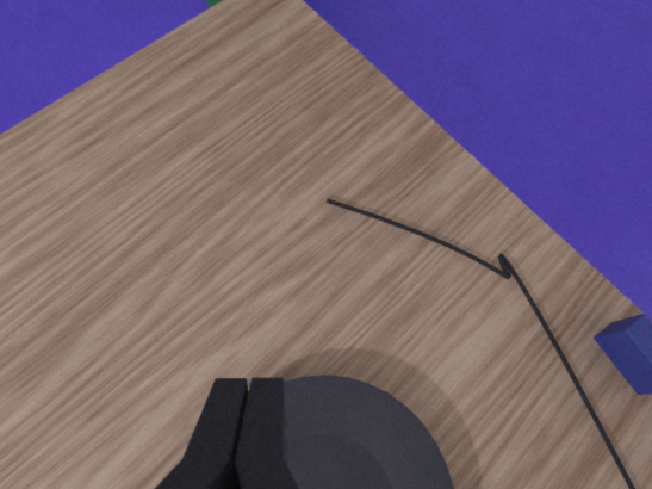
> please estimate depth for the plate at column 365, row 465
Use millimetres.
The plate at column 365, row 465 has a depth from the camera of 328 mm.
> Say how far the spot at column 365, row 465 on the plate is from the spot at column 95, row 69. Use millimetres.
A string stretched from the spot at column 365, row 465 on the plate to the spot at column 95, row 69 would measure 1235 mm.
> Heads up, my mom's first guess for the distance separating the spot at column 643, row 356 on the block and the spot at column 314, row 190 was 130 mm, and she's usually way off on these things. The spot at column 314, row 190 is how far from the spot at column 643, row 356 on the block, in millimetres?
Taking depth into account, the spot at column 643, row 356 on the block and the spot at column 314, row 190 are 277 mm apart.
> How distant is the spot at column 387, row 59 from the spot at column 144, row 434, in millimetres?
Measured point to point, the spot at column 144, row 434 and the spot at column 387, row 59 are 1275 mm apart.
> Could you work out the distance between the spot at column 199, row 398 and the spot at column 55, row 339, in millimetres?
The vector from the spot at column 199, row 398 to the spot at column 55, row 339 has a length of 107 mm.
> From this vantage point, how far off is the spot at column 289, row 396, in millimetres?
The camera is separated from the spot at column 289, row 396 by 326 mm.
